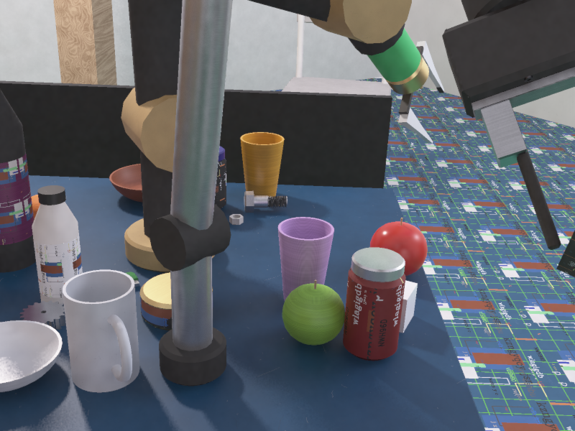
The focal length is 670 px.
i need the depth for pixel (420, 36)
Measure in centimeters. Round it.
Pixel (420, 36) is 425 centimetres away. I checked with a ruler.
425
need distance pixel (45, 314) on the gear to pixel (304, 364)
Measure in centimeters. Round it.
26
